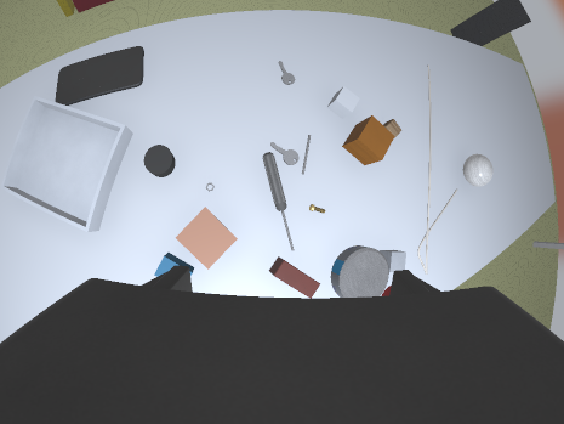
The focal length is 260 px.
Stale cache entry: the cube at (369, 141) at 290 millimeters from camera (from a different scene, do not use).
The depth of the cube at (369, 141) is 334 millimeters.
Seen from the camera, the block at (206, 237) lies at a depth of 296 millimeters.
